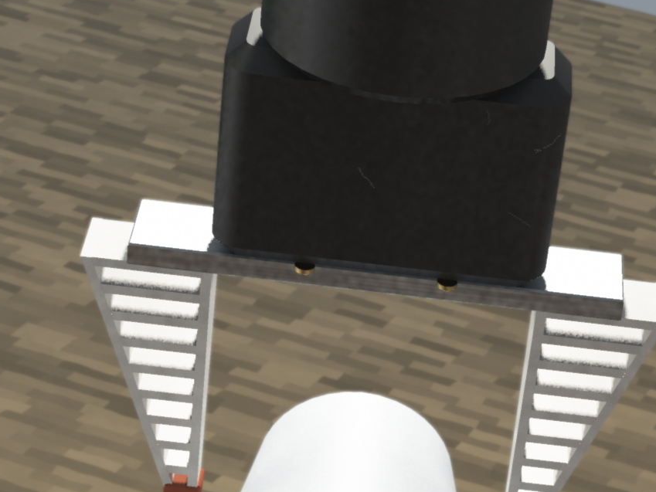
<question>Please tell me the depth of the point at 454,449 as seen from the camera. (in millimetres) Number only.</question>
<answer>3385</answer>
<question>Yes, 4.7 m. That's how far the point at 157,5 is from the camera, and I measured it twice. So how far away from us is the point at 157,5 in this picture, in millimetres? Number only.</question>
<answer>4700</answer>
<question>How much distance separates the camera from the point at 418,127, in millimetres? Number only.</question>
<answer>584</answer>
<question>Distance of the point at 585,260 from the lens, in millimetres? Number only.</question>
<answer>621</answer>
